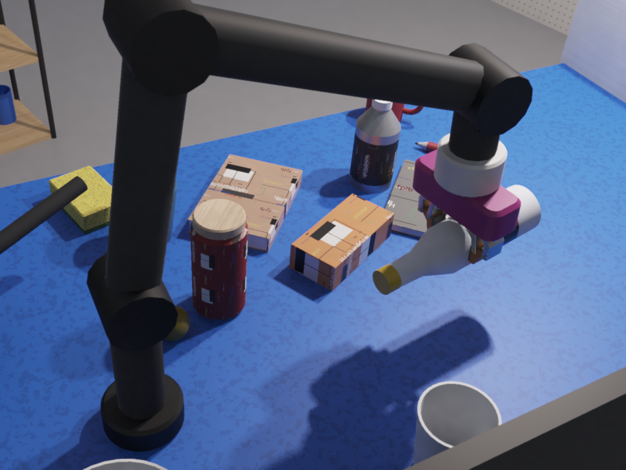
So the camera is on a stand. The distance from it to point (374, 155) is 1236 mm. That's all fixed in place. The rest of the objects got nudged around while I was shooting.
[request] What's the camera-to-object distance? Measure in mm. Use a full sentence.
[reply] In camera coordinates, point (374, 155) has a depth of 1236 mm.
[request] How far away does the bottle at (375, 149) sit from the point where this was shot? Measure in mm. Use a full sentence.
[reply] The camera is separated from the bottle at (375, 149) by 1228 mm.
